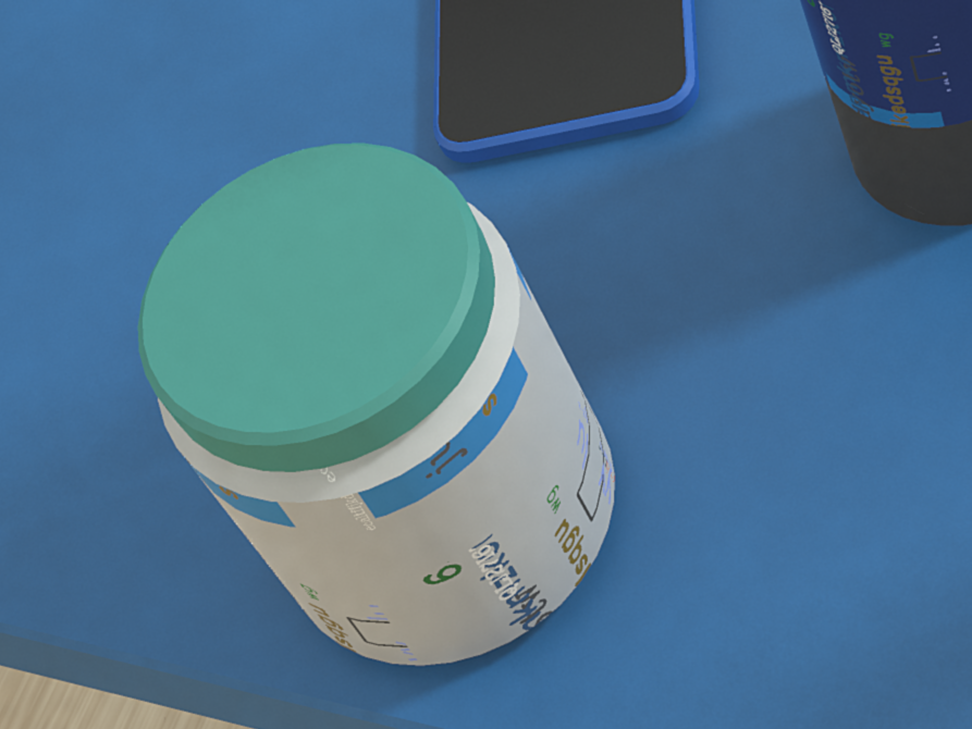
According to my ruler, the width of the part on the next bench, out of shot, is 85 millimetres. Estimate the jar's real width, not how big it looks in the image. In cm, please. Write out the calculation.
Distance ≈ 56.6 cm
Endpoints: (212, 492), (545, 320)
Span in pixels = √((545 - 212)² + (492 - 320)²) = 375 px
Focal length ≈ 2550 px
Real span = distance × span in pixels / focal length = 56.6 × 375 / 2550 = 8.3 cm
